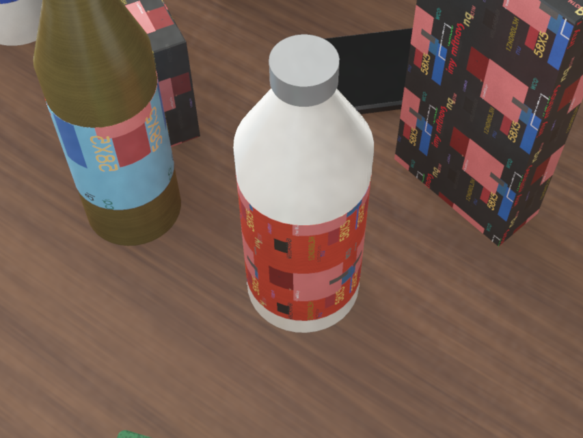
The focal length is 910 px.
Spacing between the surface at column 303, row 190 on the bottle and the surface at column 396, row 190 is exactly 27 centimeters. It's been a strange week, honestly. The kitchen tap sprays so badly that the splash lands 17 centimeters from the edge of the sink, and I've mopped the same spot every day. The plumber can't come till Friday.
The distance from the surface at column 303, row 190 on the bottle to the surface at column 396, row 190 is 27 centimeters.
